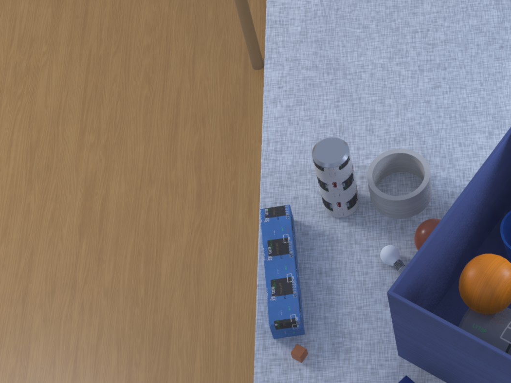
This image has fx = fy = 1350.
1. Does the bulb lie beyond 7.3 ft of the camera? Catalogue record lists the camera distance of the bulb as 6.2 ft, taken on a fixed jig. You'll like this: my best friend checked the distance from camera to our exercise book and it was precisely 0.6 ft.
No
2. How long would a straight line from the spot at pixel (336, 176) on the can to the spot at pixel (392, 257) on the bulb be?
Straight line: 0.5 ft.
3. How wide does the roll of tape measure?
0.3 ft
